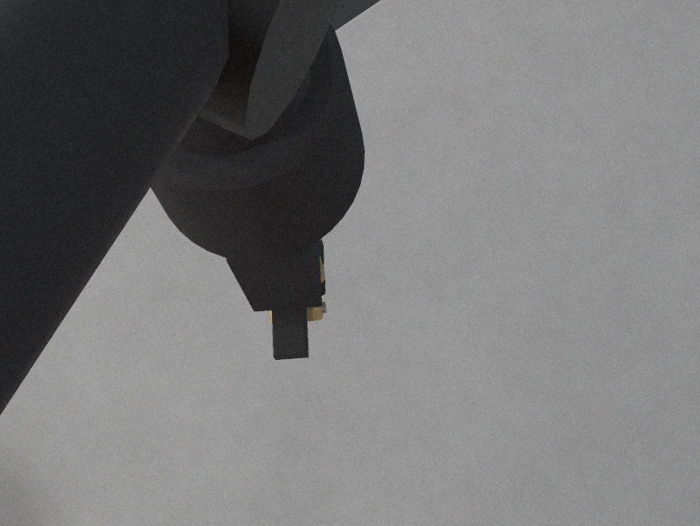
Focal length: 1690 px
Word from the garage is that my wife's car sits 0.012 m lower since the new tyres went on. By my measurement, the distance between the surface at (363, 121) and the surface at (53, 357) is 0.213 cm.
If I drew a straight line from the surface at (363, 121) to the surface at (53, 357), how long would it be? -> It looks closer to 0.213 m, so I'd double-check that 0.213 cm.
